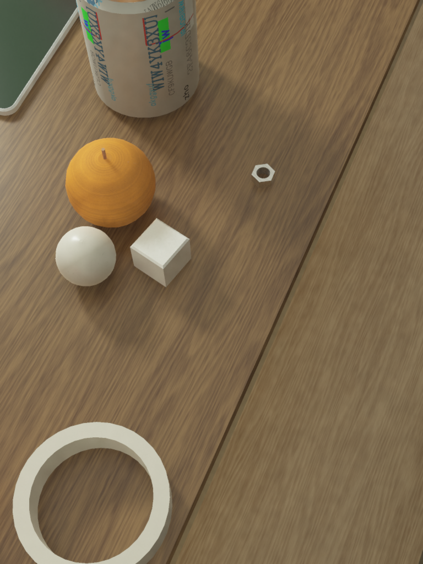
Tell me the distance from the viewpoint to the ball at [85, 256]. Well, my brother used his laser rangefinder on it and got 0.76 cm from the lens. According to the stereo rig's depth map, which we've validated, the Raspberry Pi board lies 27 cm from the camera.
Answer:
It looks closer to 54.1 cm, so I'd double-check that 0.76 cm.
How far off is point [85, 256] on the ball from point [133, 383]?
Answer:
9.3 cm
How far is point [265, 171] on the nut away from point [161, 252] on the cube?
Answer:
12 cm
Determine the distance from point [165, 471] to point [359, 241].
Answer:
91.3 cm
